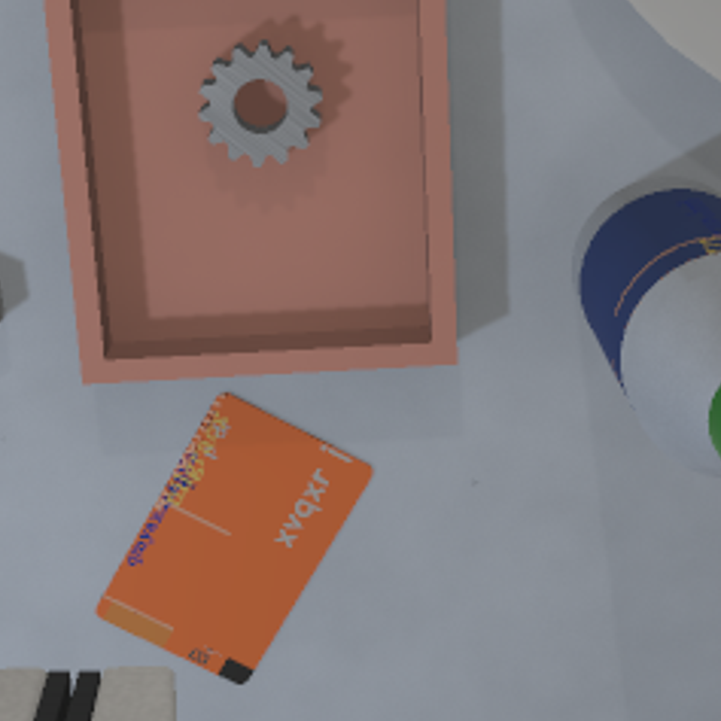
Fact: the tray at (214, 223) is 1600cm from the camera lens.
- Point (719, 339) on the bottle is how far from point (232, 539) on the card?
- 18.8cm.
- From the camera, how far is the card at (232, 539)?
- 48.1cm.
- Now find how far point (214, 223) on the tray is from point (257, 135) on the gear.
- 3.3cm.
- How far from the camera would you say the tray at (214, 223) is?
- It looks closer to 44.2cm, so I'd double-check that 1600cm.
